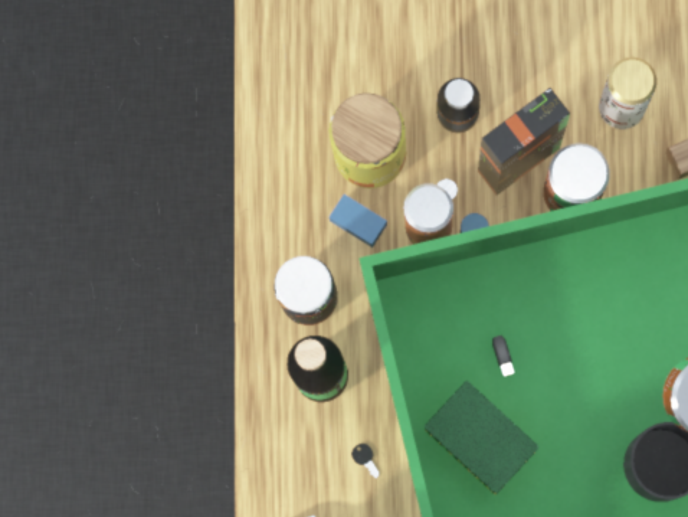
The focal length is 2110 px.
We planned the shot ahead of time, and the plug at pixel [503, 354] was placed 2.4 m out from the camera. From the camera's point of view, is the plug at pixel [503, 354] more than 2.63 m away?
No.
